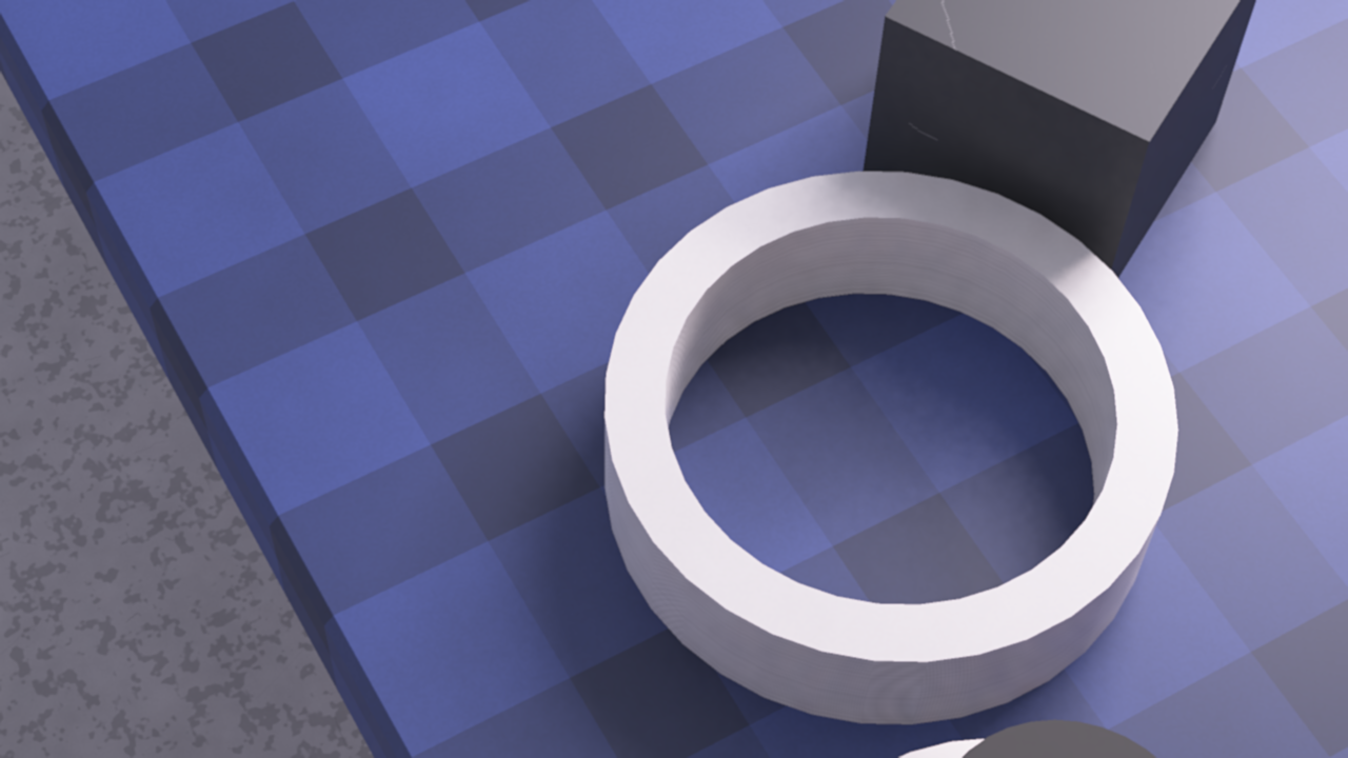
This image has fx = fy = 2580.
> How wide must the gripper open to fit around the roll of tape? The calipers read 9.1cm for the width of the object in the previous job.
Maybe 9.5cm.
